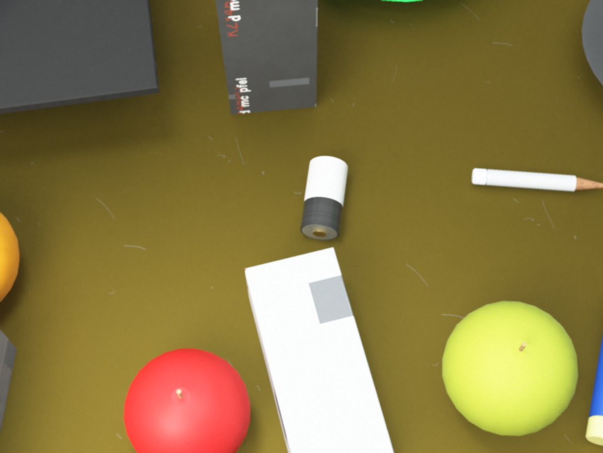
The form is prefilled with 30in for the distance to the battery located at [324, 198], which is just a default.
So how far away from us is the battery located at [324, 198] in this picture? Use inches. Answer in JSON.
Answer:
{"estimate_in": 26.3}
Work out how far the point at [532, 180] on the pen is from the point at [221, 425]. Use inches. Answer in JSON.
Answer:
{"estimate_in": 10.7}
